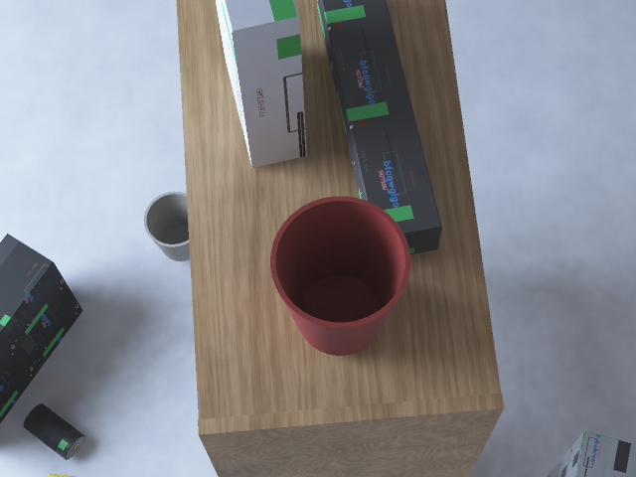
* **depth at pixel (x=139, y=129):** 155.3 cm
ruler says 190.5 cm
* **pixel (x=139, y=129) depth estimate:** 190.5 cm
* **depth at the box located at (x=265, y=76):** 88.8 cm
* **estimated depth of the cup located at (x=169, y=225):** 183.1 cm
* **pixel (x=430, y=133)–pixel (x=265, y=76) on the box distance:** 19.5 cm
